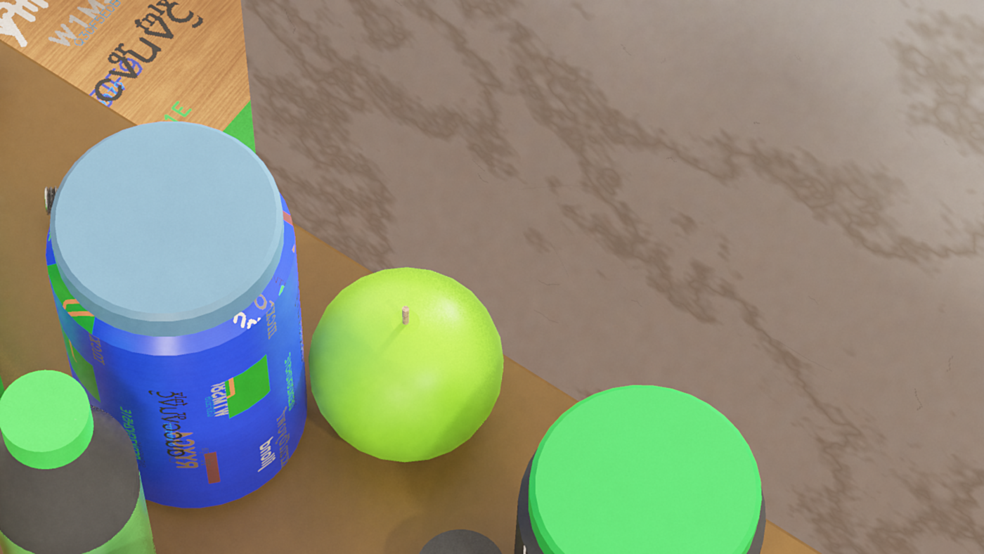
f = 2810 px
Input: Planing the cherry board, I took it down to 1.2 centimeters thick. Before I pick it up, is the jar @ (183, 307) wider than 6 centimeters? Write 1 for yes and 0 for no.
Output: 1
